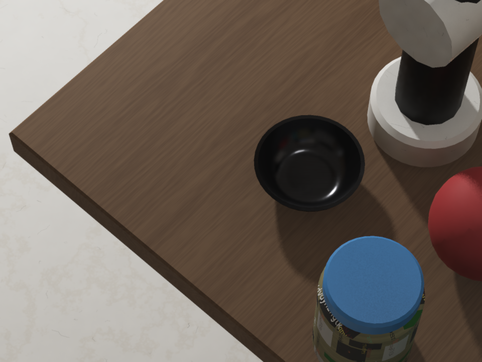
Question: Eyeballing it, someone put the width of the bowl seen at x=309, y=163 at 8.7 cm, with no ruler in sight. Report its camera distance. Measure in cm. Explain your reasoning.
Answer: Actual size ~ 8.1 cm
Edge pixels: (254, 163), (364, 163)
Size in the image = 364 - 254 = 110 px
Focal length ~ 1300 px
Distance = focal length * actual size / size in the image = 1300 * 8.1 / 110 = 95.7 cm
